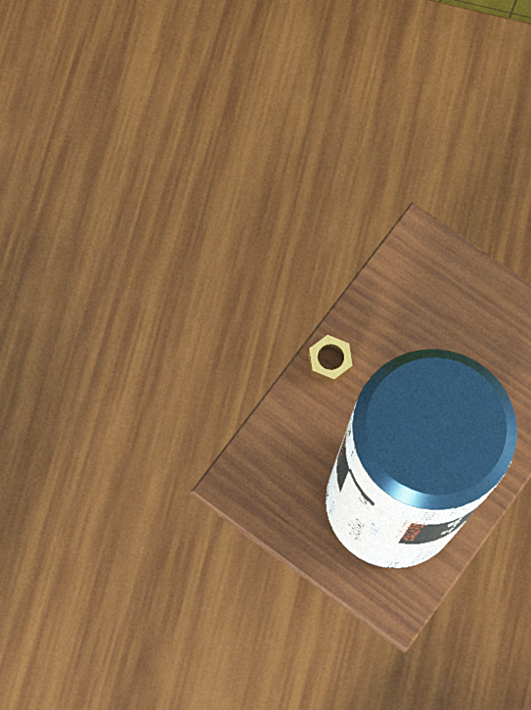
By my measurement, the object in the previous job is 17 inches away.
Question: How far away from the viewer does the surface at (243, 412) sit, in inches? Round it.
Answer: 37 inches.

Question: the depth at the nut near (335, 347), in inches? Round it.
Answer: 26 inches.

